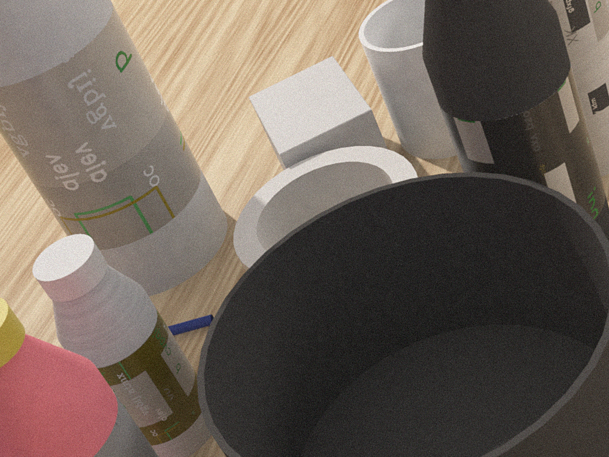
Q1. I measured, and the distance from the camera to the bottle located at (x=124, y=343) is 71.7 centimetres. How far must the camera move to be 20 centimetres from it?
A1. 51.7 centimetres

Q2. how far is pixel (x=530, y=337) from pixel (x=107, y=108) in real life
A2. 34.3 centimetres

